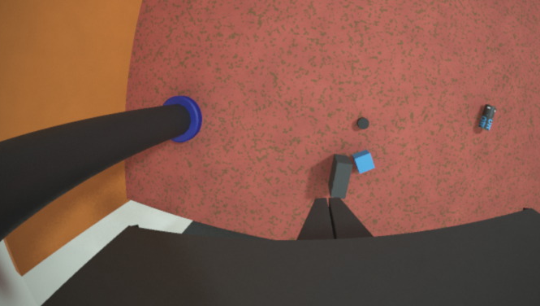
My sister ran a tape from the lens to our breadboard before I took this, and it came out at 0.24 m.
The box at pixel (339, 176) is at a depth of 0.39 m.
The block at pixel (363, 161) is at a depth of 0.41 m.
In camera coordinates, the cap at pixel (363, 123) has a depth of 0.41 m.
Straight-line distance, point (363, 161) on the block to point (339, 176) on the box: 0.06 m.
